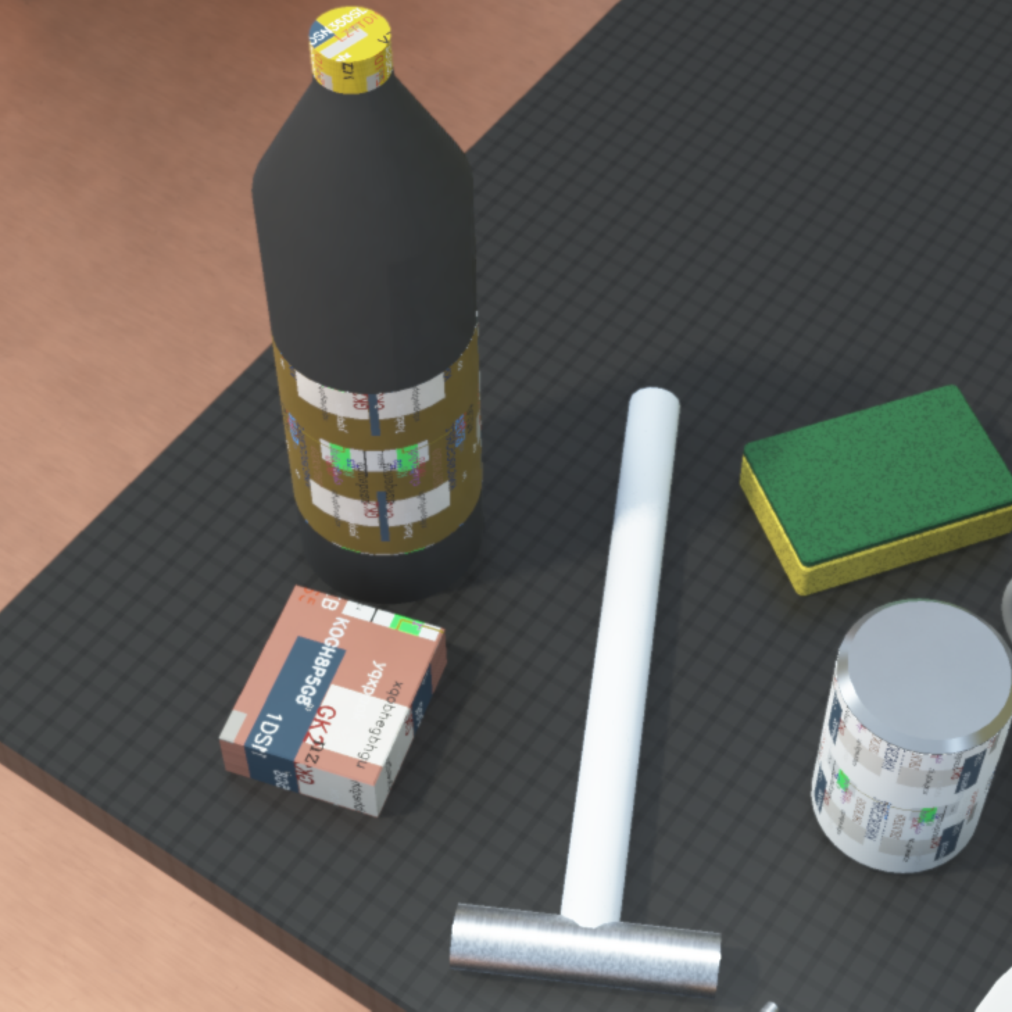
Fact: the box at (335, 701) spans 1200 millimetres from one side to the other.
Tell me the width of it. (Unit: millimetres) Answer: I think there's been a mix-up: it looks like 76 millimetres, not 1200 millimetres.
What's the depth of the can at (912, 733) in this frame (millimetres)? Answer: I'd estimate 876 millimetres.
